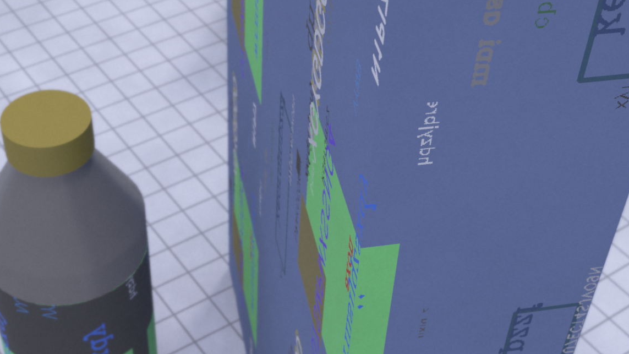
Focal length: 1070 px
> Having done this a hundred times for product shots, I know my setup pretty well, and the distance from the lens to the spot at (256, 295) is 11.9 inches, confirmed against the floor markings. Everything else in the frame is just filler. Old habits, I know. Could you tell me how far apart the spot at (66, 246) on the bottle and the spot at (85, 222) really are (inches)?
0.3 inches
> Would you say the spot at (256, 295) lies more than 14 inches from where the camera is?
no
